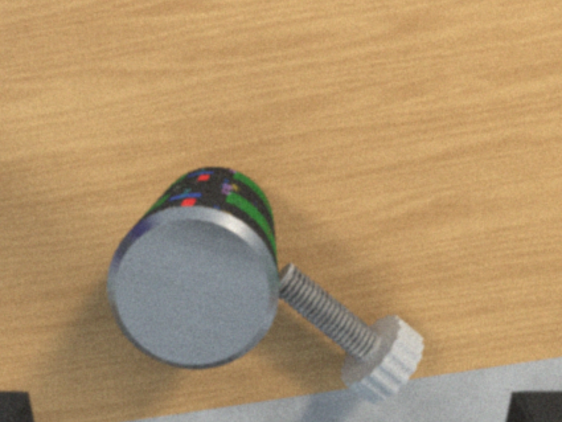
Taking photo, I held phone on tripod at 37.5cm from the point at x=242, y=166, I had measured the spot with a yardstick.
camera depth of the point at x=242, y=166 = 37.5cm
